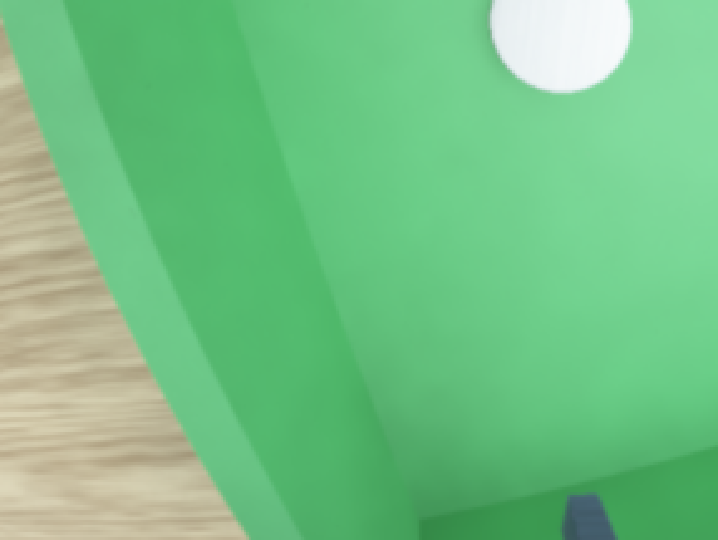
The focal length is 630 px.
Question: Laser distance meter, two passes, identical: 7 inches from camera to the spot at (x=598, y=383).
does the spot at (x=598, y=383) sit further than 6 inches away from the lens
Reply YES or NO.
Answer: YES

